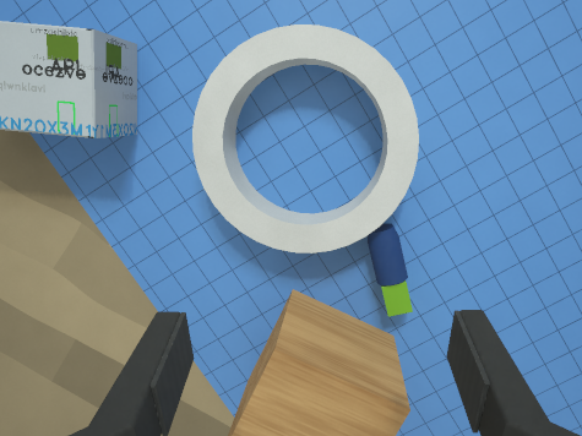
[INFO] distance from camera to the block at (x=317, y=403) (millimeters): 183
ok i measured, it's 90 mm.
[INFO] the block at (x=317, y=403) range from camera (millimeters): 90
